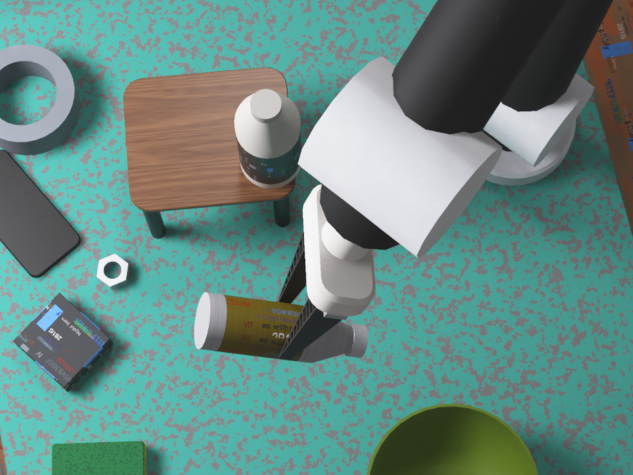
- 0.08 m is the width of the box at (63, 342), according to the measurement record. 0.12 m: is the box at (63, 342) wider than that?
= No
